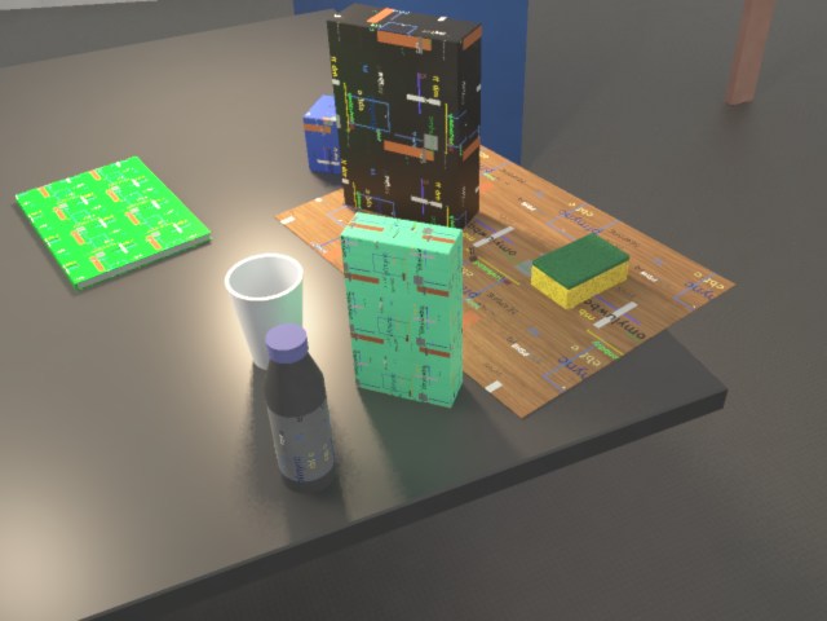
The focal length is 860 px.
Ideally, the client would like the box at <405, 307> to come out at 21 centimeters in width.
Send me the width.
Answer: 9.7 centimeters
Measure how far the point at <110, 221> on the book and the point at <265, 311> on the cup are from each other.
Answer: 35.6 centimeters
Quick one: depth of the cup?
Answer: 75.6 centimeters
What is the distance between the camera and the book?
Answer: 101 centimeters
